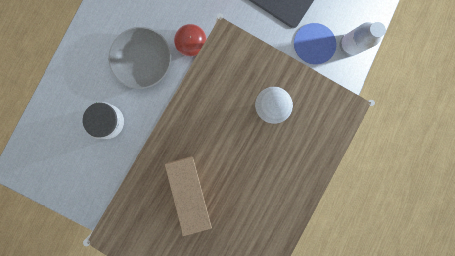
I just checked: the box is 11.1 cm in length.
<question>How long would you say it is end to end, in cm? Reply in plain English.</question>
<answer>The answer is 11.1 cm.</answer>
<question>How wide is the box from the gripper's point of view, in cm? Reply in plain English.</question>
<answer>4.5 cm wide.</answer>
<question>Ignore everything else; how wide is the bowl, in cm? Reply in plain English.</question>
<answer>14.4 cm wide.</answer>
